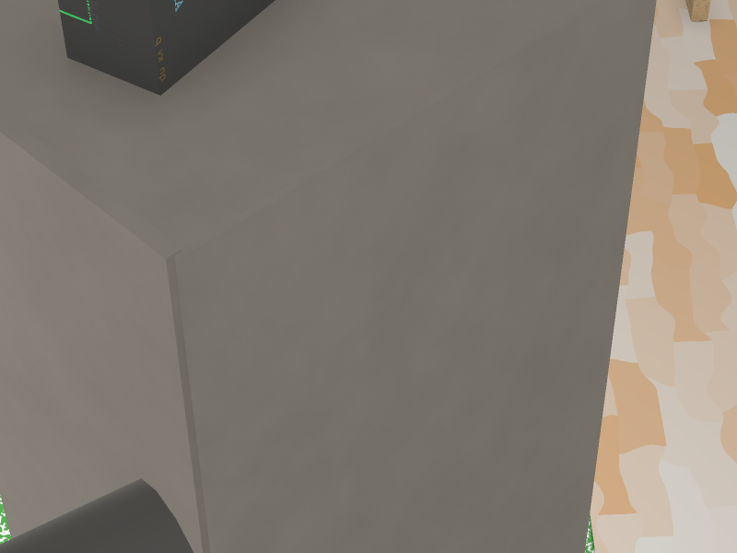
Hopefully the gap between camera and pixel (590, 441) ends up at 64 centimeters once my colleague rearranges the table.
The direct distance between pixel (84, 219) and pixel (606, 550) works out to 164.5 centimeters.
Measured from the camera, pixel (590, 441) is 112.2 centimeters away.
